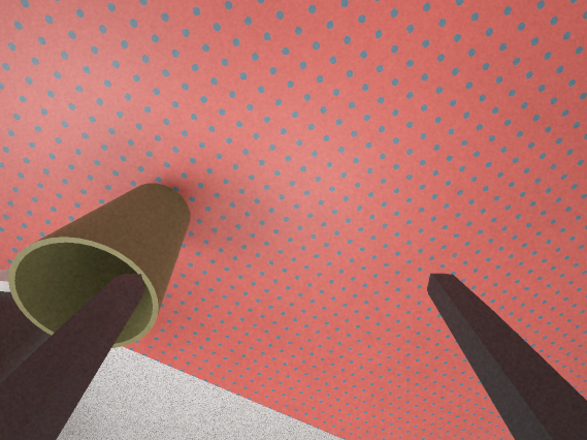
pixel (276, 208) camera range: 26 centimetres
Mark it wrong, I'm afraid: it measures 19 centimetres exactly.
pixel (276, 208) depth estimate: 19 centimetres
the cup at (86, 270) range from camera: 15 centimetres
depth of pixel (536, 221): 20 centimetres
